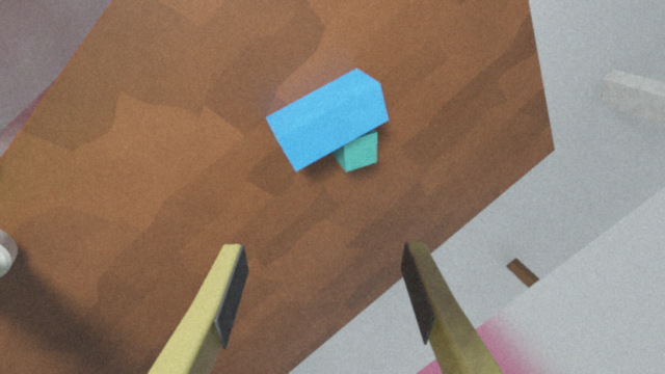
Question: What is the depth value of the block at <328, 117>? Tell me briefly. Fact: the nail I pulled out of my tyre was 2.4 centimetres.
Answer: Roughly 33 centimetres from the viewpoint.

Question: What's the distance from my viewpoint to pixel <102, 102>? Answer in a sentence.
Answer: The camera is 29 centimetres from pixel <102, 102>.

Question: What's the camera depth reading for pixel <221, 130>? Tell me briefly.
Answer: Around 35 centimetres.

